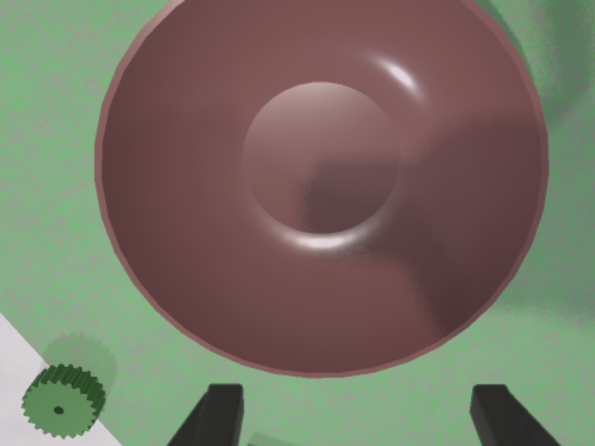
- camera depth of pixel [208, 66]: 9 inches
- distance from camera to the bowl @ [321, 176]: 11 inches
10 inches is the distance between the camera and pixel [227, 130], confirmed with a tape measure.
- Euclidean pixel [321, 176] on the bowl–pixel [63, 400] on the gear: 7 inches
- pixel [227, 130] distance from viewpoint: 10 inches
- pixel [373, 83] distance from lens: 10 inches
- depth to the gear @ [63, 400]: 12 inches
